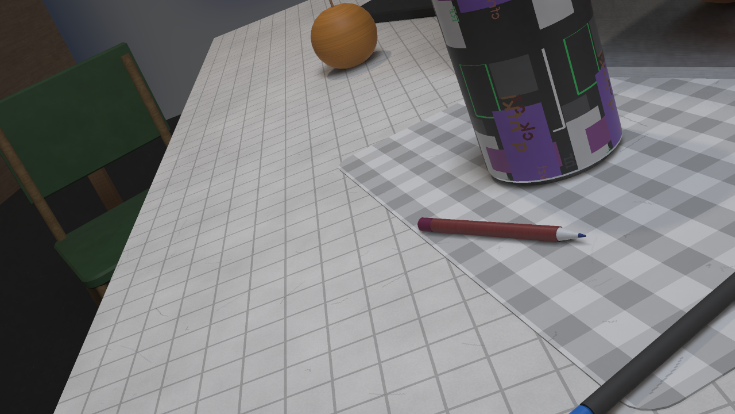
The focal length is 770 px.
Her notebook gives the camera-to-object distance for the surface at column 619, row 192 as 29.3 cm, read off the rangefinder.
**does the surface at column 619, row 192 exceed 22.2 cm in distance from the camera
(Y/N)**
Y

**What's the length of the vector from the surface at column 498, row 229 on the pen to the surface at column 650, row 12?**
It comes to 22.2 cm.

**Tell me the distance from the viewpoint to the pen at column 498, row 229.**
The camera is 29.2 cm from the pen at column 498, row 229.

